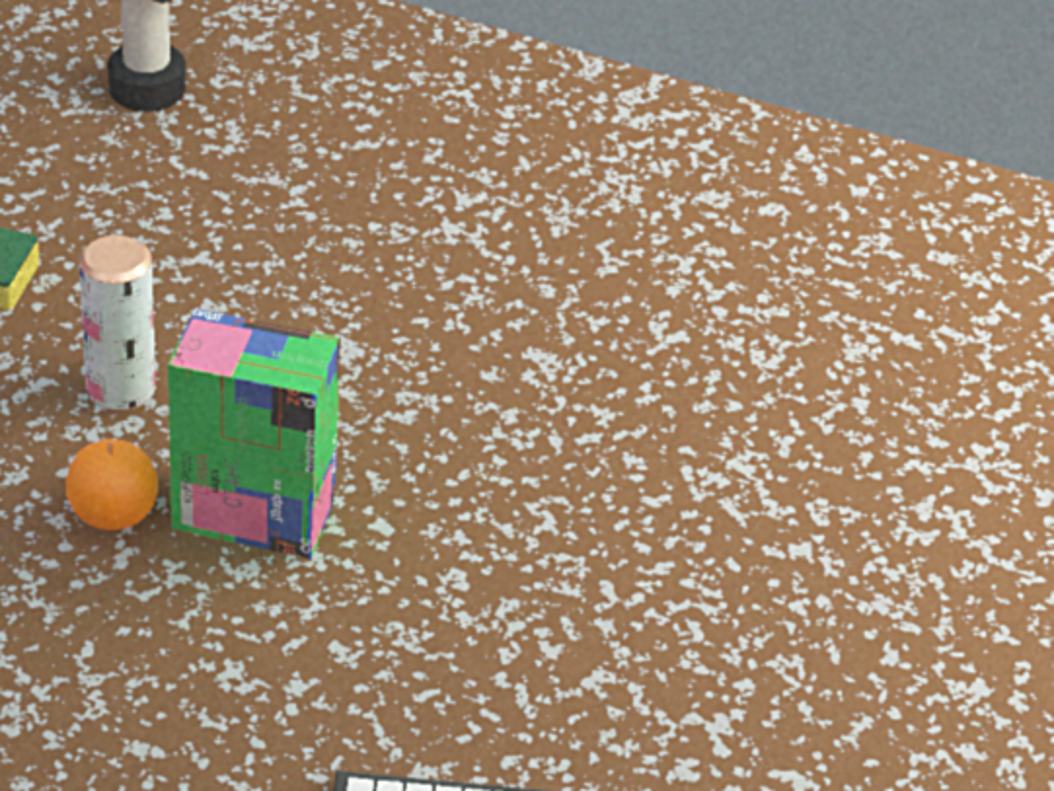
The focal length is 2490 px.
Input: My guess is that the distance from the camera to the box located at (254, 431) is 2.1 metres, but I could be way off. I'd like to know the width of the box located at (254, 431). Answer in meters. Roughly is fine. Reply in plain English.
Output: Just about 0.1 metres.
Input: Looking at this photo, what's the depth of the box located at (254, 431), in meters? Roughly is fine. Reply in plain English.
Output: It's roughly 1.7 metres from the lens.
